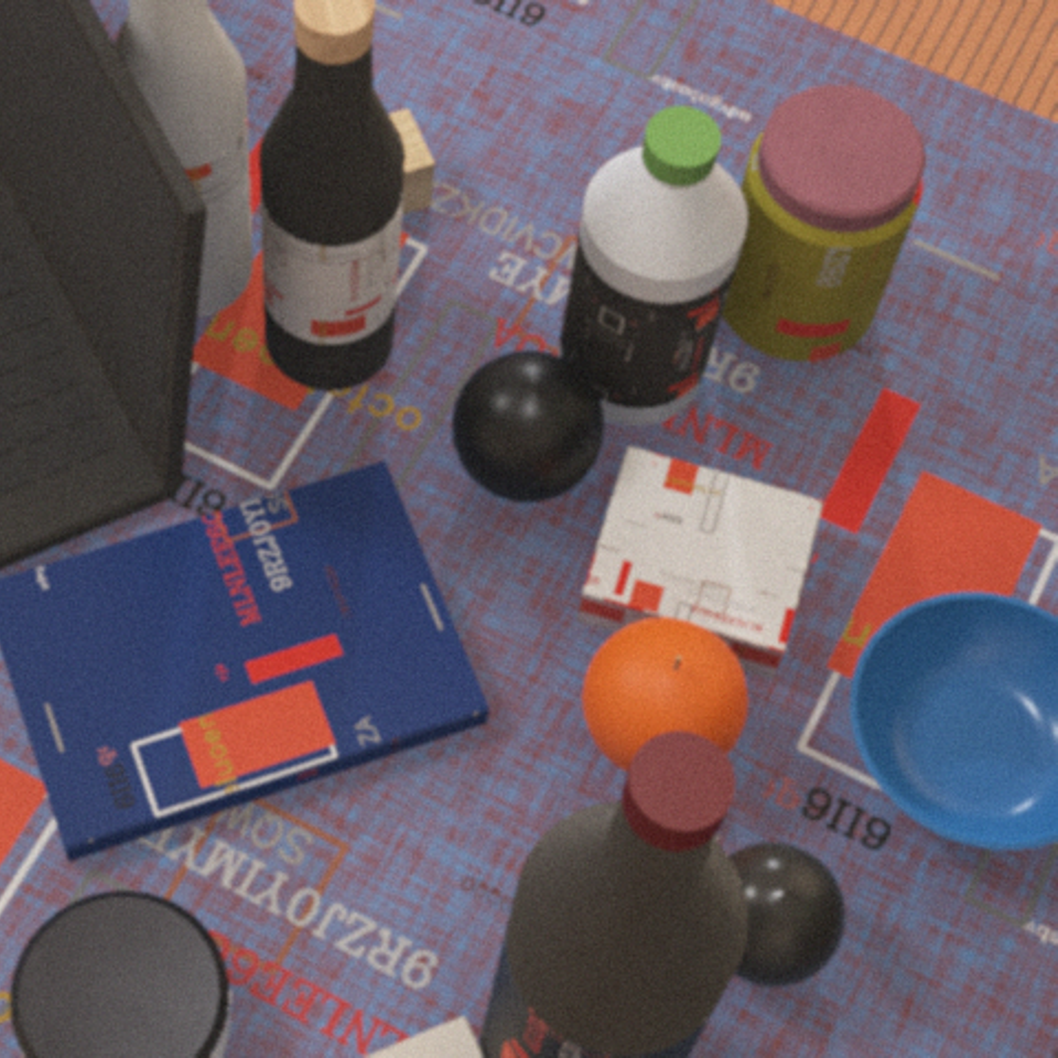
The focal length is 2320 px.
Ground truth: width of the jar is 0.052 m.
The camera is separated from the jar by 0.713 m.
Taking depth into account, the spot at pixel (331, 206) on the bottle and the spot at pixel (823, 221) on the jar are 0.154 m apart.
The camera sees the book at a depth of 0.717 m.
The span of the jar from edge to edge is 0.052 m.
